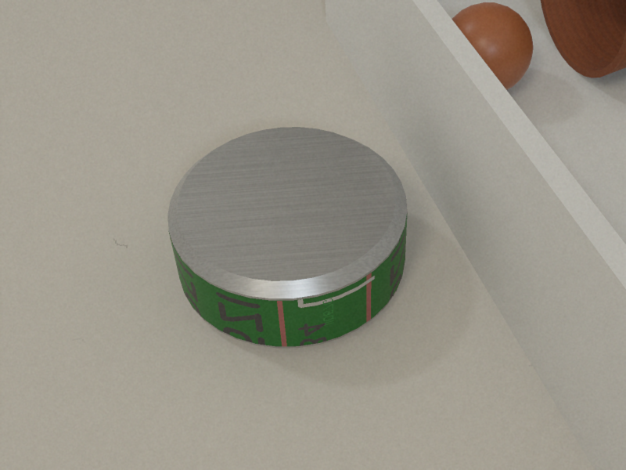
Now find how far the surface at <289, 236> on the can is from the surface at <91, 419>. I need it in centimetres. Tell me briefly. Looks like 9 centimeters.
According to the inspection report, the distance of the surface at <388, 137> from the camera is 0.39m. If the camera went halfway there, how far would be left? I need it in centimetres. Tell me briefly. It works out to 19.5 centimeters.
